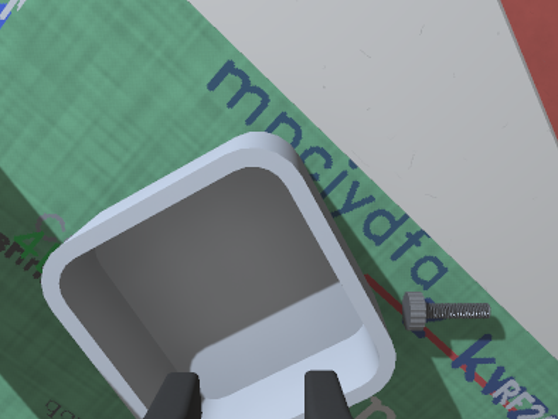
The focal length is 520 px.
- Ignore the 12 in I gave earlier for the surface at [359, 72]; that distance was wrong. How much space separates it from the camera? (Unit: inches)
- approximately 9.2 in
